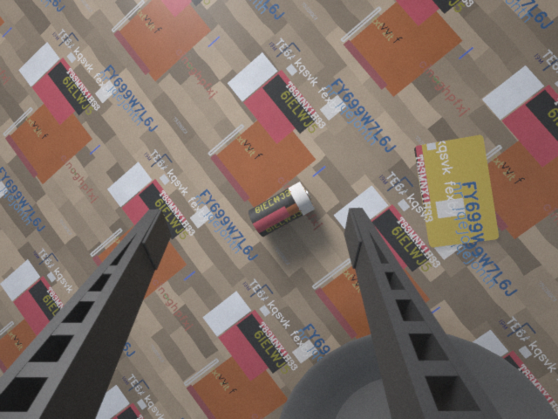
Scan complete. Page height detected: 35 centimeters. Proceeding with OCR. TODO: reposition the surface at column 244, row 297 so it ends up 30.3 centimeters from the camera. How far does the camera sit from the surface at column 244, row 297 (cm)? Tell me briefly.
That's 25.3 cm.

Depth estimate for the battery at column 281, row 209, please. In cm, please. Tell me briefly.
The camera is 22.2 cm from the battery at column 281, row 209.

